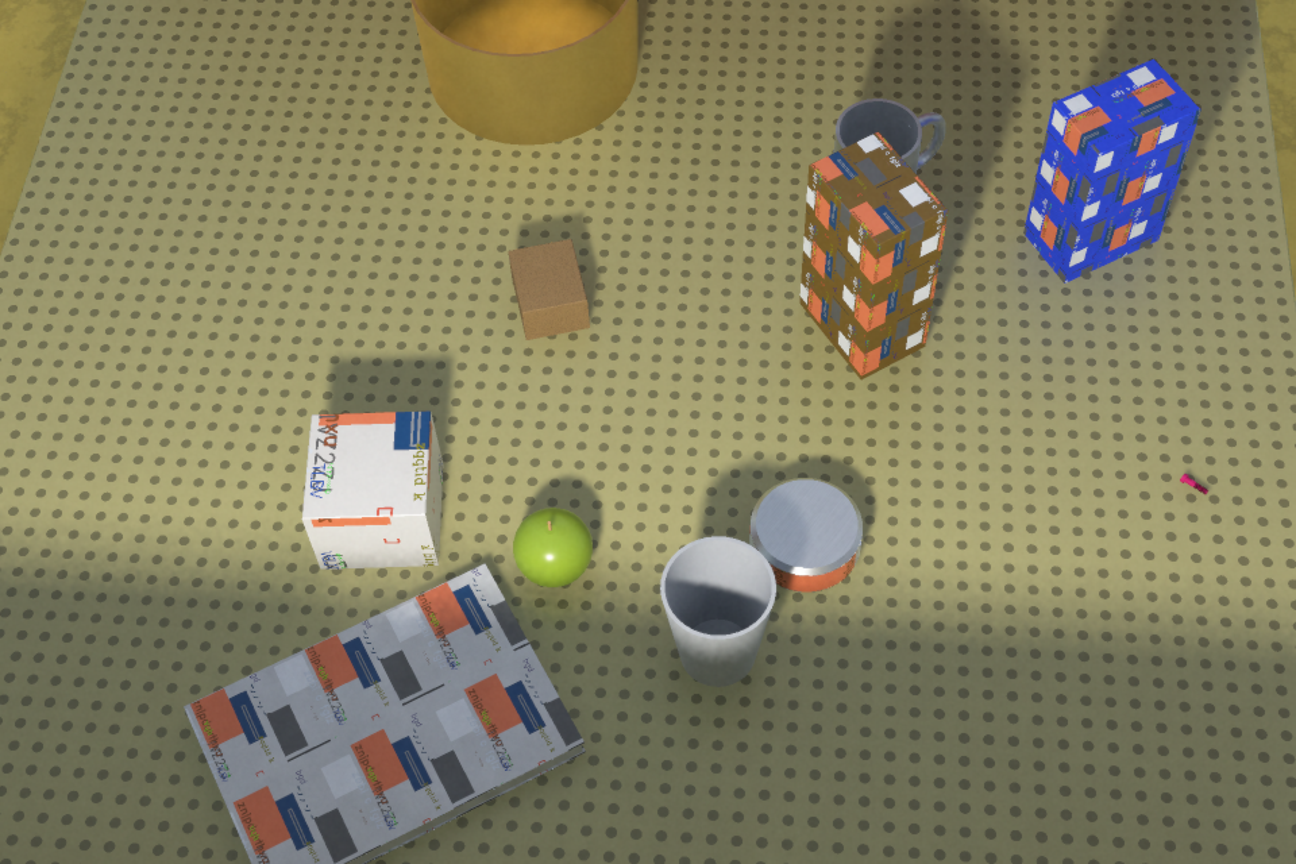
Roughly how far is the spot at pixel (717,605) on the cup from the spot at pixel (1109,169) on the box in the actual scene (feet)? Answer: 1.5 ft
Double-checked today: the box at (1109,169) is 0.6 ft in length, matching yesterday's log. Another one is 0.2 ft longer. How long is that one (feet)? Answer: 0.8 ft
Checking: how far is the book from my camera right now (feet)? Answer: 4.3 ft
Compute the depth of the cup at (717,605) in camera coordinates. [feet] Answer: 4.4 ft
